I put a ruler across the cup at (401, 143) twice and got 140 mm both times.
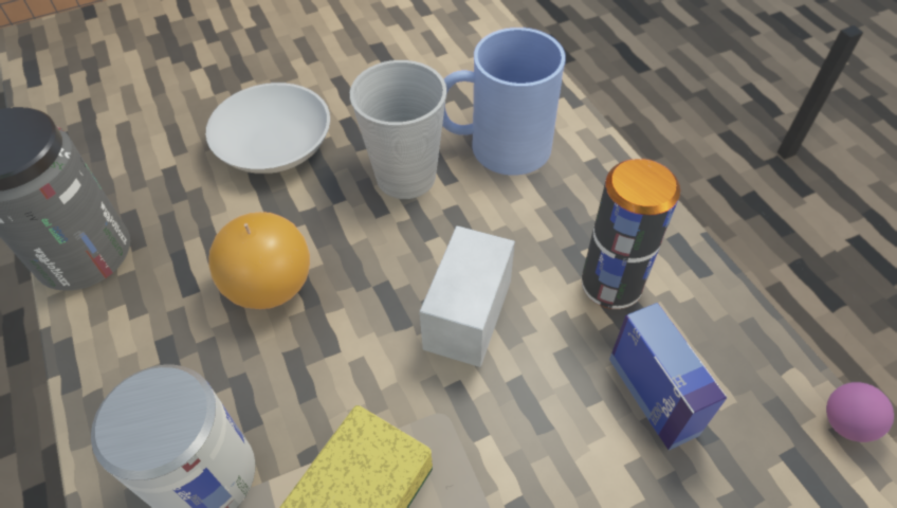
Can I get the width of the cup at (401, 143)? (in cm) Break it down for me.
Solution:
Real size = 14.0 cm (given)
There's nothing to calculate: the width is 14.0 cm.
